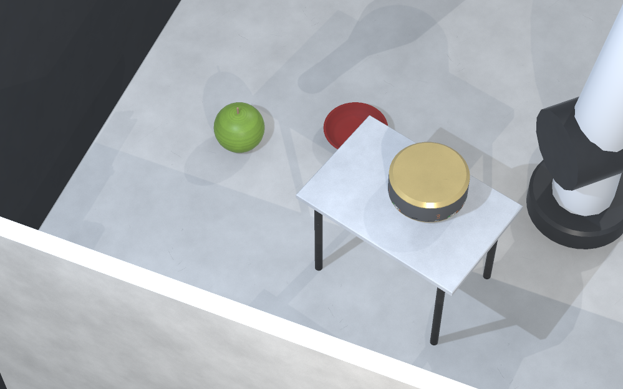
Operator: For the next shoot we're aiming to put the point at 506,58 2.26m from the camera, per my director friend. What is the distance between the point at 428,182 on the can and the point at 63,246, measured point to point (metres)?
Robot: Approx. 0.38m.
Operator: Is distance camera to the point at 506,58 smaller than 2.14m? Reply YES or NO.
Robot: YES.
